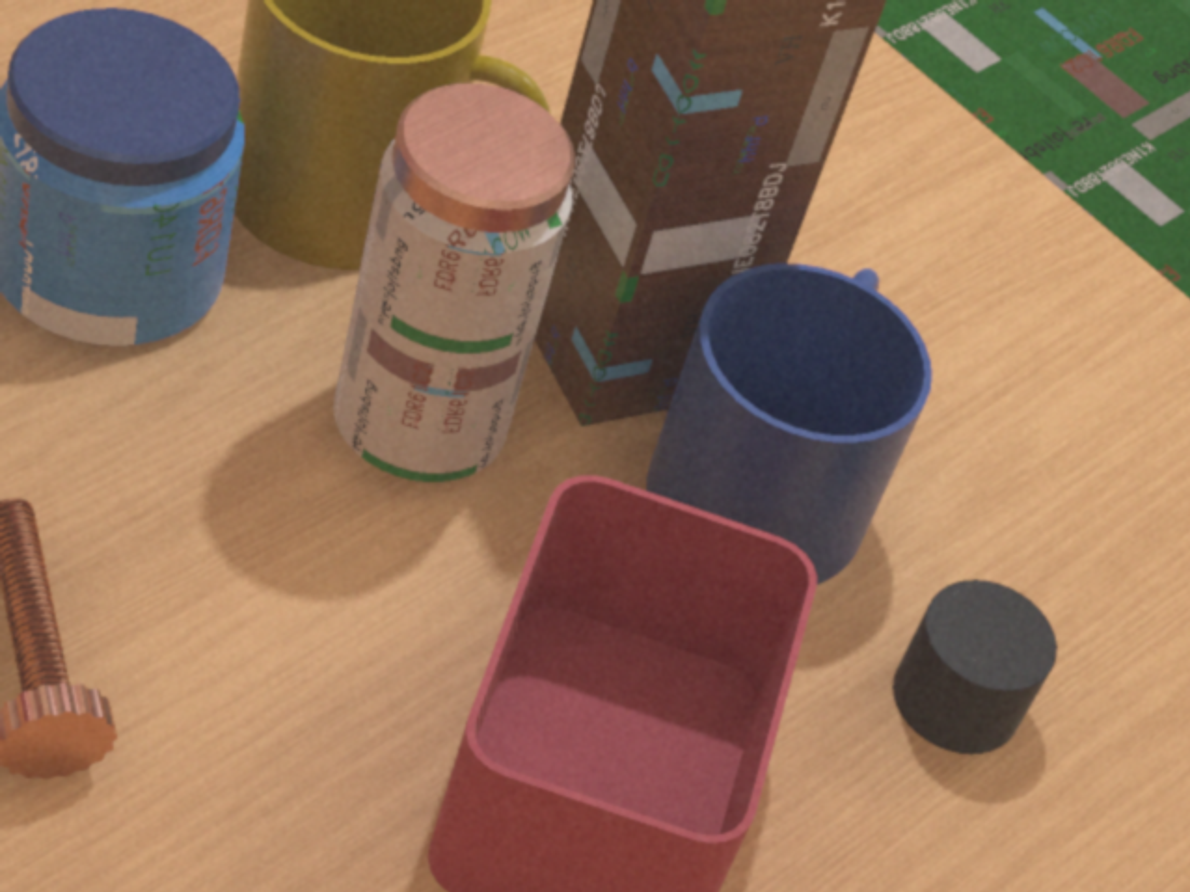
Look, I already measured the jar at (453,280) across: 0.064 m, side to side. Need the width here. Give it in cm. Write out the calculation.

True size ≈ 6.4 cm, as given
No estimate is needed, so the answer is 6.4 cm.
